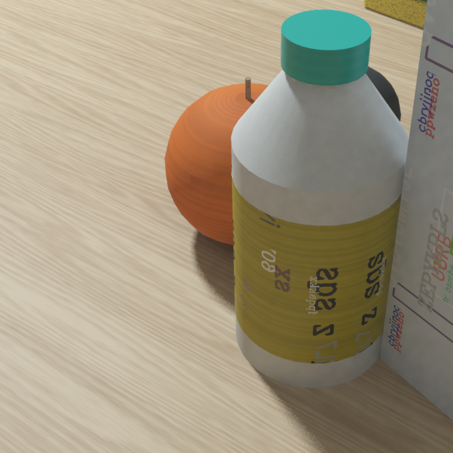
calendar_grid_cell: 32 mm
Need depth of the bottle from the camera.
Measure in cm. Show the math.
Real size ≈ 6.1 cm
Endpoints: (232, 187), (399, 209)
Size in the image = √((399 − 232)² + (209 − 187)²) = 168 px
Focal length ≈ 830 px
Distance = focal length × real size / size in the image = 830 × 6.1 / 168 = 30.1 cm
